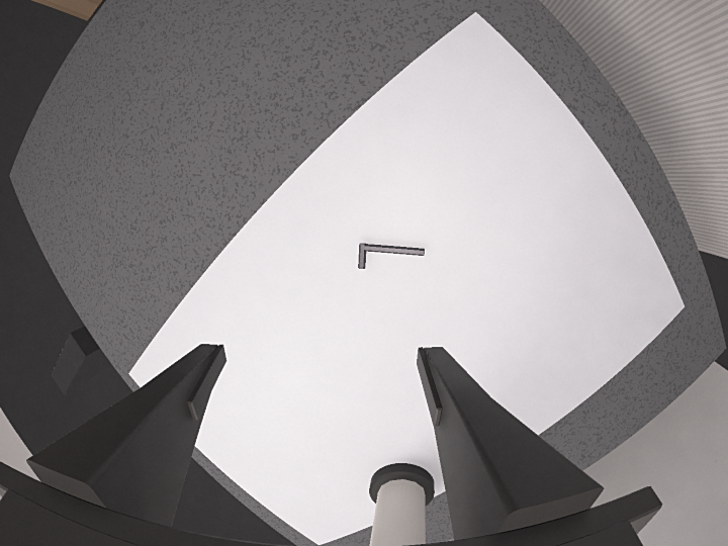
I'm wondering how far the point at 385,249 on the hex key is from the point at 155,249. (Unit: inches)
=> 11.7
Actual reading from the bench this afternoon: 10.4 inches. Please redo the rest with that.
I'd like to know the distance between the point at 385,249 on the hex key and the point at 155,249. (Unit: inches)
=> 10.4
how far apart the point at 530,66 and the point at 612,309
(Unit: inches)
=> 10
